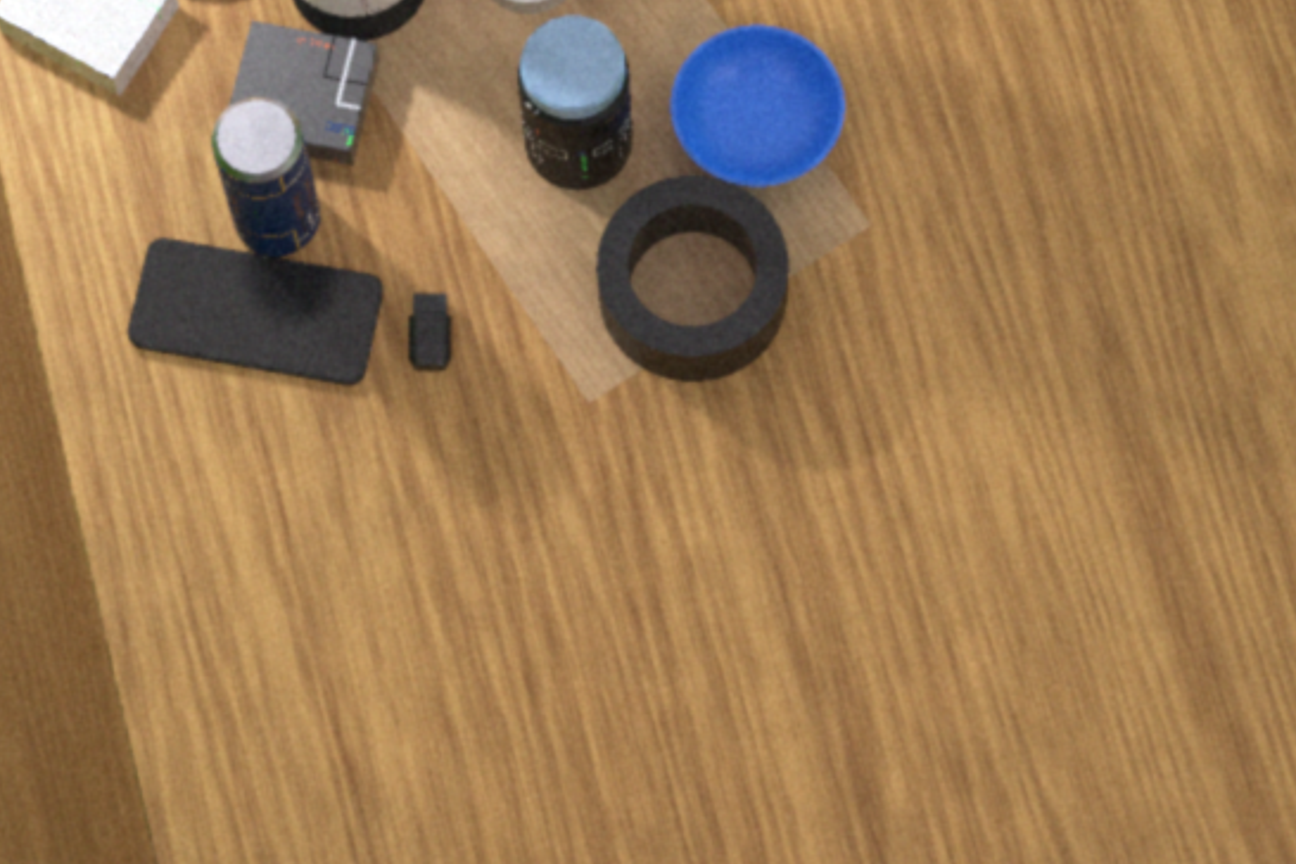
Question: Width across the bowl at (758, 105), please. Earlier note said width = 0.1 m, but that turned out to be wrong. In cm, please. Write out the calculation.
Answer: Distance ≈ 269.8 cm
Opposite edges: (672, 106), (843, 106)
Apparent size = 843 - 672 = 171 px
Focal length ≈ 4460 px
Real size = distance · apparent size / focal length = 269.8 · 171 / 4460 = 10.3 cm
